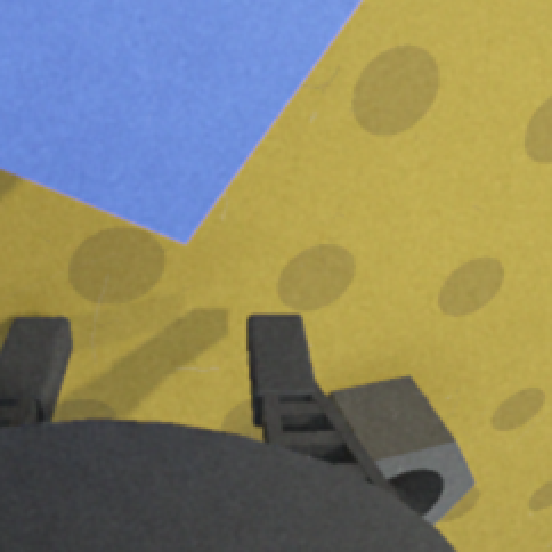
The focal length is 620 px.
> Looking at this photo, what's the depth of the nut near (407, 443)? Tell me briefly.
Depth: 152 millimetres.
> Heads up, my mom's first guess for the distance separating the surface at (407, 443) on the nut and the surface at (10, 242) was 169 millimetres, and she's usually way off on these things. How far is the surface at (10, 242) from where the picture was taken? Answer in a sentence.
I'd estimate 104 millimetres.
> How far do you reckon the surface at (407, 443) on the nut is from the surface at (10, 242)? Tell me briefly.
Roughly 99 millimetres in a straight line.
